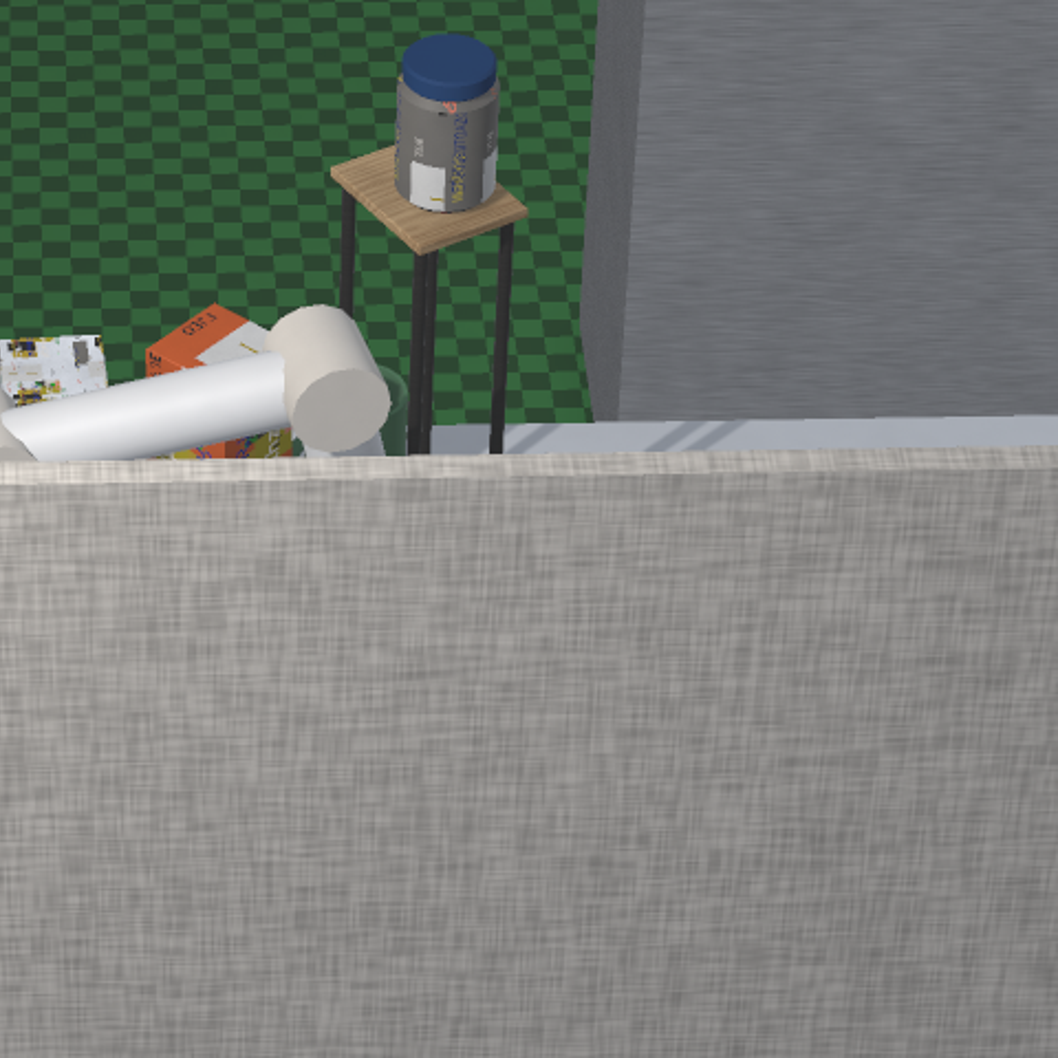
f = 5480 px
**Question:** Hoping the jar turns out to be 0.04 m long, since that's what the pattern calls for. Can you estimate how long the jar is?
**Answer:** 0.11 m

